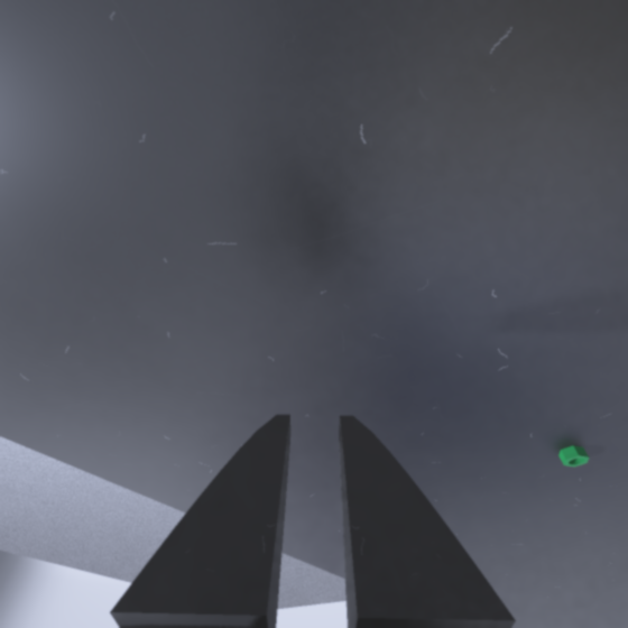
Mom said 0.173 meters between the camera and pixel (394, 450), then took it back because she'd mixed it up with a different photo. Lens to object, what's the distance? Approximately 0.224 meters.
